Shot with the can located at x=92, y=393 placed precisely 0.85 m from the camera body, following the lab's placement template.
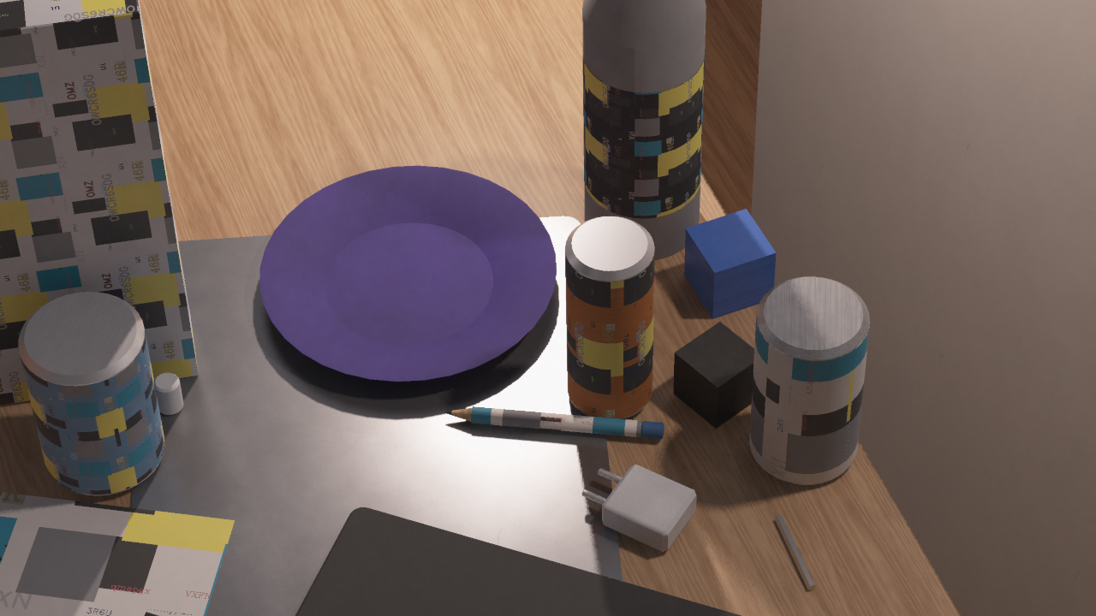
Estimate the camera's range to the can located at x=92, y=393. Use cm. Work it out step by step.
Depth ≈ 85.0 cm (from the question)
No estimate is needed, so the answer is 85.0 cm.
